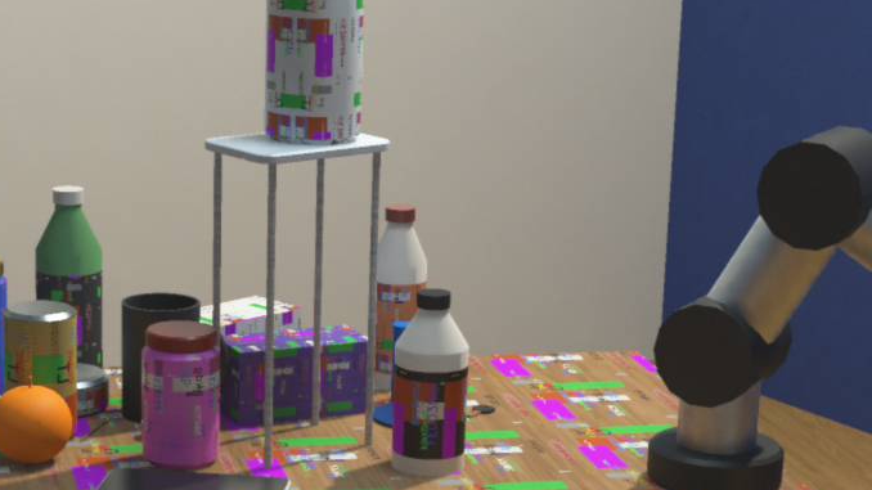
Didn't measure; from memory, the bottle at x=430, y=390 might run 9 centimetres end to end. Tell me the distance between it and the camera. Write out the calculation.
True size ≈ 16.6 cm
Opposite edges: (427, 475), (434, 289)
Size in pixels = sqrt((434 - 427)^2 + (475 - 289)^2) = 186 px
Focal length ≈ 2350 px
Depth = focal length * true size / size in pixels = 2350 * 16.6 / 186 = 209.7 cm
